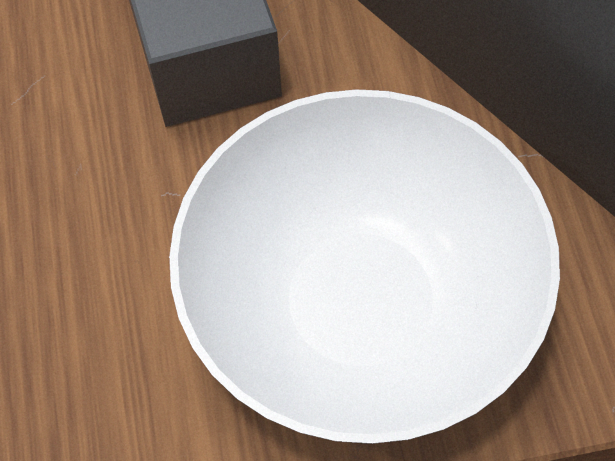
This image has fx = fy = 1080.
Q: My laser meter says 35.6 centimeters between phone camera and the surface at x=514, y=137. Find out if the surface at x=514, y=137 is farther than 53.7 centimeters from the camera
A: No
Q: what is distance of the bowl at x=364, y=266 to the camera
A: Approx. 33.3 centimeters
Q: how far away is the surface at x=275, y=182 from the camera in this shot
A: Approx. 33.1 centimeters
